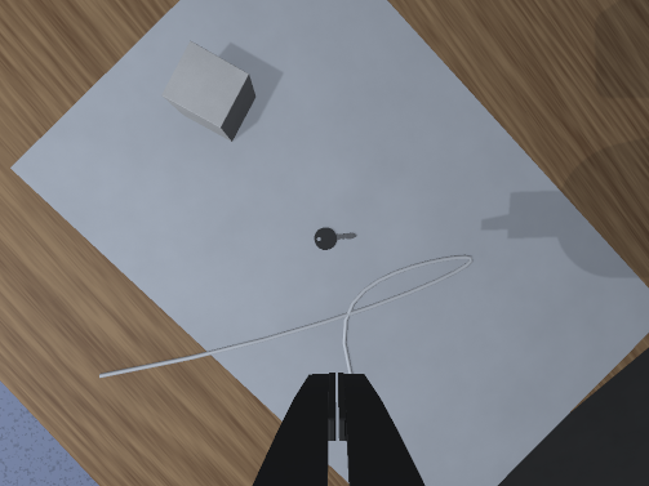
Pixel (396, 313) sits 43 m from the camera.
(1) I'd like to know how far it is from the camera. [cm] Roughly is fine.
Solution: That 43 m doesn't fit this picture. I'd estimate 43 cm.
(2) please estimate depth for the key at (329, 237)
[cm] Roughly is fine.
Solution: approximately 41 cm
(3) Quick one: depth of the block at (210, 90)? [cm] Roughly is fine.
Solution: approximately 34 cm
